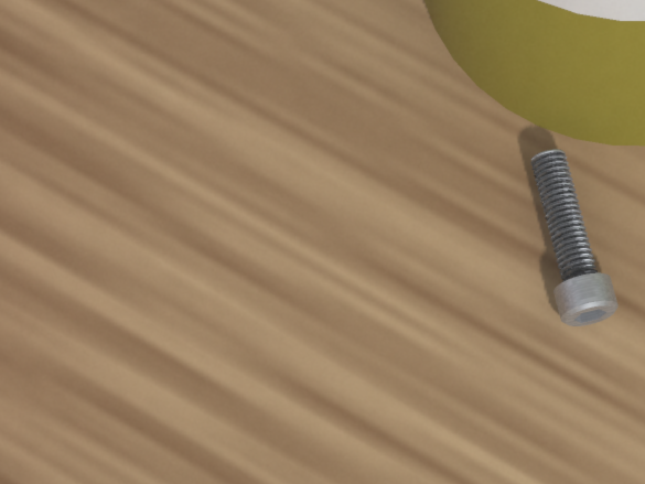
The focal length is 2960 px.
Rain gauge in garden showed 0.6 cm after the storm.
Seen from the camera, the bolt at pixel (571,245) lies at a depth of 38.8 cm.
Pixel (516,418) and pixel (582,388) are 1 cm apart.
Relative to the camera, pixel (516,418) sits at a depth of 38.6 cm.
